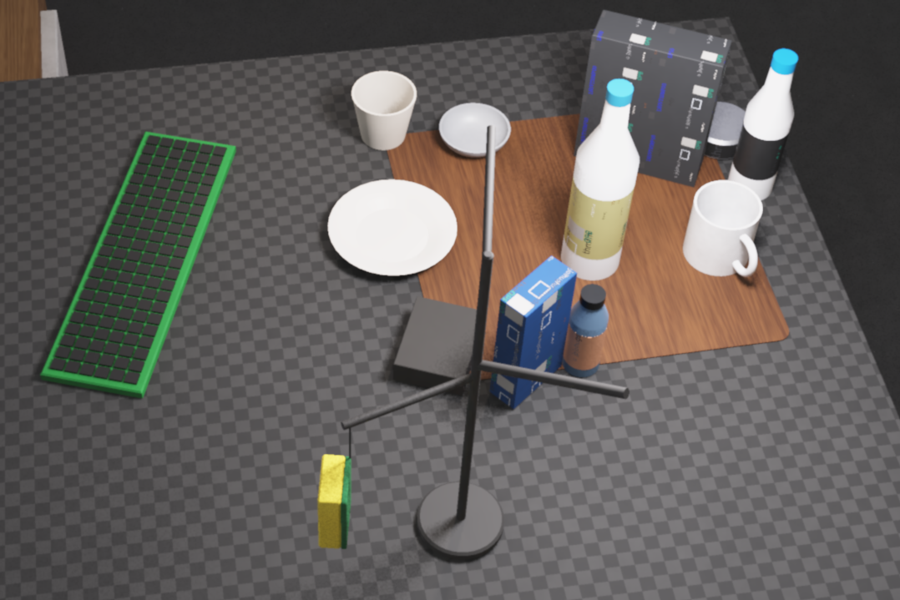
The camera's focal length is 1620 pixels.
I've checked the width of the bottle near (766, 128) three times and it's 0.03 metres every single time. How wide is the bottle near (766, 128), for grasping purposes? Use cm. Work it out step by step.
True size = 3.0 cm (given)
Answer: 3.0 cm
